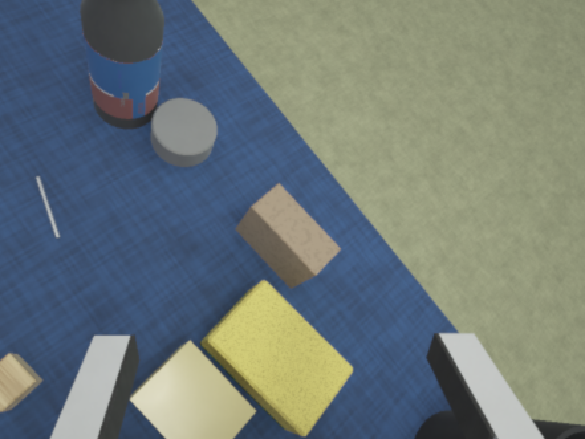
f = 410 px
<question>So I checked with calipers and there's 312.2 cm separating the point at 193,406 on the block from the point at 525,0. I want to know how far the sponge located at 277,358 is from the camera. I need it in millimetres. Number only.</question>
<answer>312</answer>
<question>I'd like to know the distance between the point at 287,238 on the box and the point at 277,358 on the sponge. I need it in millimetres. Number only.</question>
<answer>94</answer>
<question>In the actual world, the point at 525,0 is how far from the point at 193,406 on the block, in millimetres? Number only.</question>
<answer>3122</answer>
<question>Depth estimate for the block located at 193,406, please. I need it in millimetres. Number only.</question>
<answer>270</answer>
